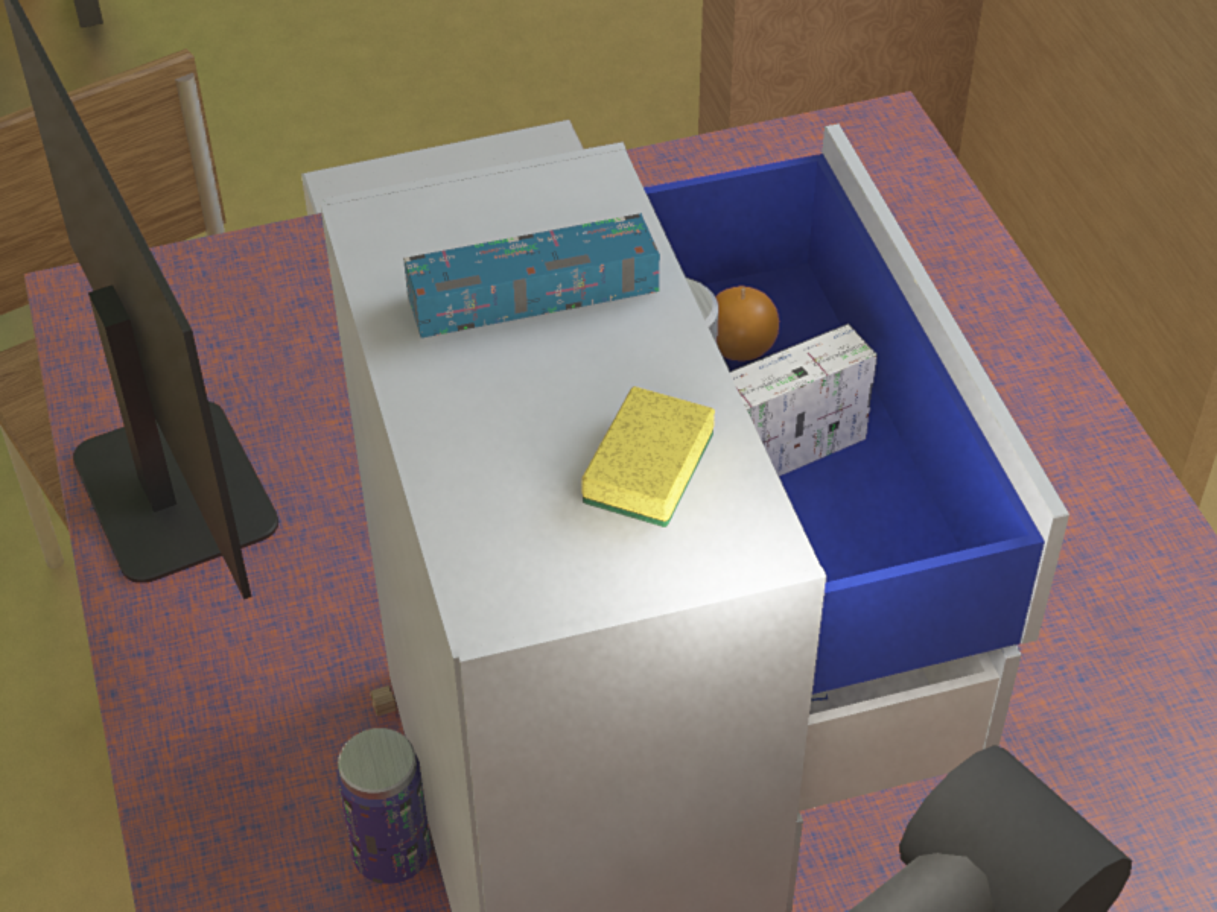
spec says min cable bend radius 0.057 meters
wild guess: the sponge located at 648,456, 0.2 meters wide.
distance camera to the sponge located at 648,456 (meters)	1.29
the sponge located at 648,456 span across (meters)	0.06
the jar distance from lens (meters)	1.7
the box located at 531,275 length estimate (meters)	0.18
